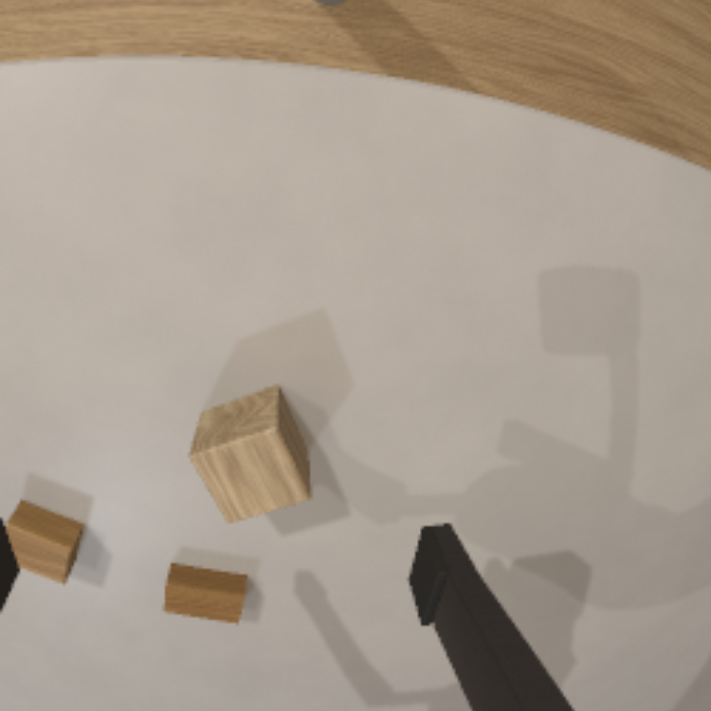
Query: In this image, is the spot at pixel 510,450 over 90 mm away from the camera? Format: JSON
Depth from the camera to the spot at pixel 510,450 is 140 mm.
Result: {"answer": true}
